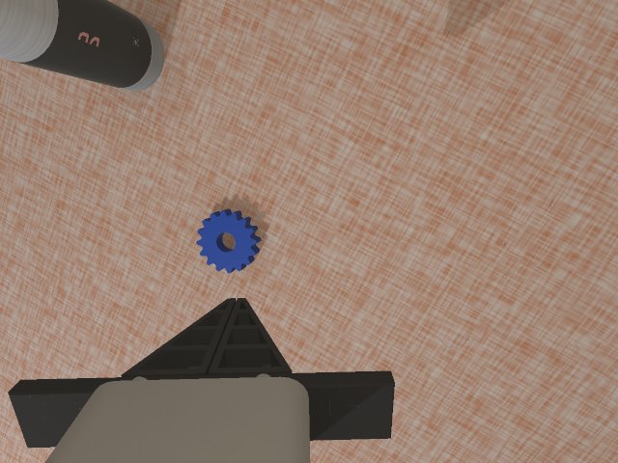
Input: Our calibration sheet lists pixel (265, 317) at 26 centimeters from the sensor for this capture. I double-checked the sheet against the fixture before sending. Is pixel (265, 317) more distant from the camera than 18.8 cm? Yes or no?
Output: yes
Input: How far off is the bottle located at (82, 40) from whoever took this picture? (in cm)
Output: 18 cm
